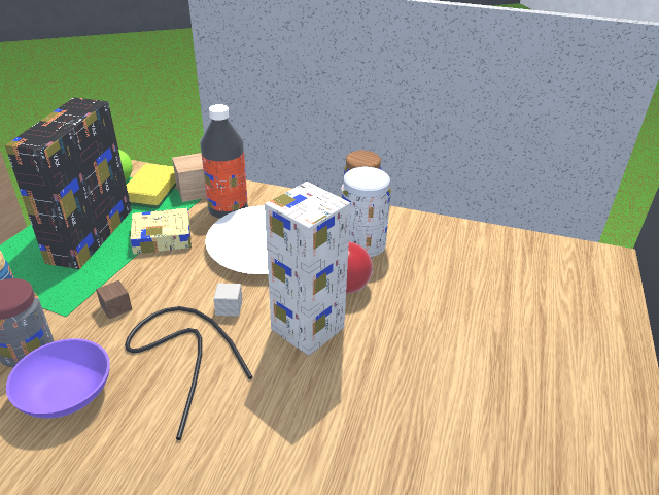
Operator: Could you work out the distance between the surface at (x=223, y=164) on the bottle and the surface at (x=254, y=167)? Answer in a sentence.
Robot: Measured in 3D, the distance from the surface at (x=223, y=164) on the bottle to the surface at (x=254, y=167) is 54.2 centimeters.
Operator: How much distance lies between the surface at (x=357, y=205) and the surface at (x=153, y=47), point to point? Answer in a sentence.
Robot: The segment joining the surface at (x=357, y=205) and the surface at (x=153, y=47) has a length of 326.6 centimeters.
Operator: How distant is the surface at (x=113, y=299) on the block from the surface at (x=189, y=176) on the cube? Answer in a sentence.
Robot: Between the surface at (x=189, y=176) on the cube and the surface at (x=113, y=299) on the block, the distance is 30.2 centimeters.
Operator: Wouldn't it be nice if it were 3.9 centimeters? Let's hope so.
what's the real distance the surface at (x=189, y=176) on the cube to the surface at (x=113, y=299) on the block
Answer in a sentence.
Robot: A string stretched from the surface at (x=189, y=176) on the cube to the surface at (x=113, y=299) on the block would measure 30.2 centimeters.
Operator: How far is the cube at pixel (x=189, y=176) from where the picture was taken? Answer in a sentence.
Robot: In camera coordinates, the cube at pixel (x=189, y=176) has a depth of 102.6 centimeters.
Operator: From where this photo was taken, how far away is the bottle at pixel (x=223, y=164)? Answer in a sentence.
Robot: The distance between the lens and the bottle at pixel (x=223, y=164) is 95 centimeters.
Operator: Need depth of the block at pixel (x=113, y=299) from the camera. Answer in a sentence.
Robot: The block at pixel (x=113, y=299) is at a depth of 79.9 centimeters.
